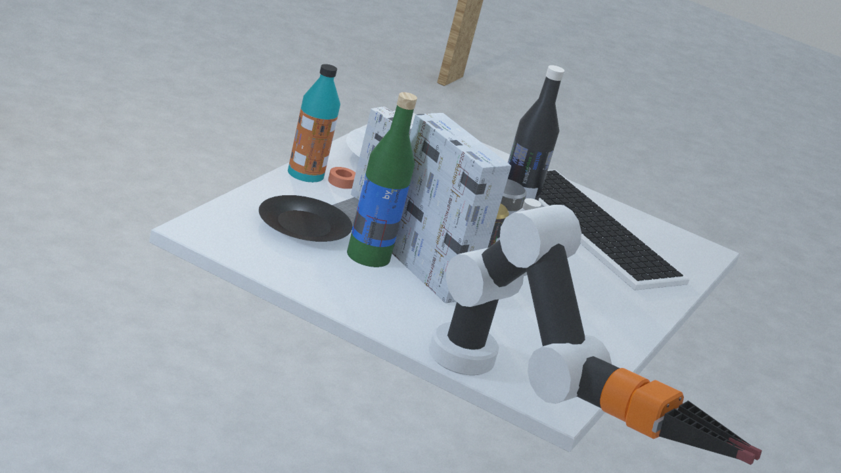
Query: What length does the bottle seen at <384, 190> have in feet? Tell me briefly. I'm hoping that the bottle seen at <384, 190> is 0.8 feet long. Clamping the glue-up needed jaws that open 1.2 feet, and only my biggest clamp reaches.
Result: 1 foot.
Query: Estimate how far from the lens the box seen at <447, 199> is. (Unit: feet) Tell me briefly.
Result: Estimated at 7.8 feet.
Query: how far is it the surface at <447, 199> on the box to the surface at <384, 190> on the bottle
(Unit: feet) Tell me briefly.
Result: Around 0.4 feet.
